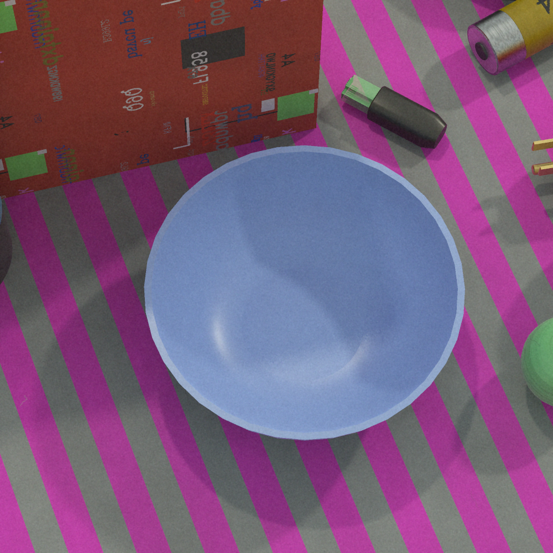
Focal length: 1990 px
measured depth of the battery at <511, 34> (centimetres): 90.8
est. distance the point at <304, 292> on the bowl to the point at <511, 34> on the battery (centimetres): 15.5
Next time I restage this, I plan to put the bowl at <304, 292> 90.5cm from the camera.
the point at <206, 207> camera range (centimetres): 86.3
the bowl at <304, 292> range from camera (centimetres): 87.8
